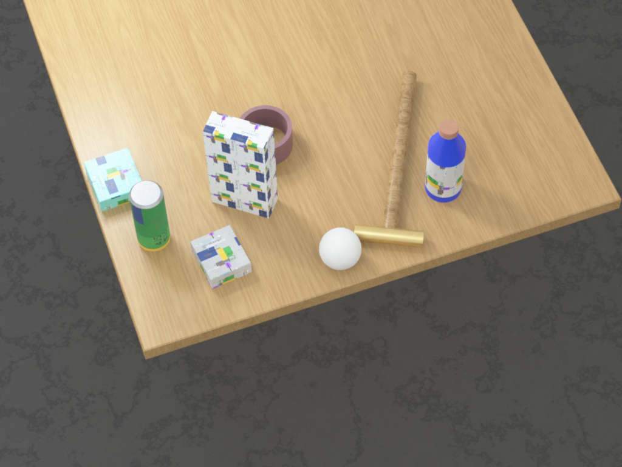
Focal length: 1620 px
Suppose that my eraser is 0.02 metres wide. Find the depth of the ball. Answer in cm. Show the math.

Physical span ≈ 6.5 cm
Edge pixels: (325, 263), (355, 234)
Span in pixels = √((355 - 325)² + (263 - 234)²) = 42 px
Distance from the camera = focal length · physical span / span in pixels = 1620 · 6.5 / 42 = 250.7 cm
